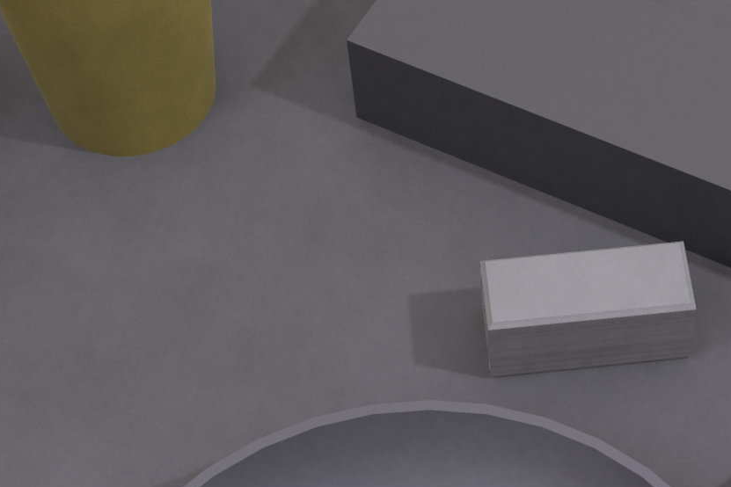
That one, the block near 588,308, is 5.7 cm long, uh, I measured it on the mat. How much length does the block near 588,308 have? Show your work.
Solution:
Real size = 5.7 cm, as given
So the length is 5.7 cm.
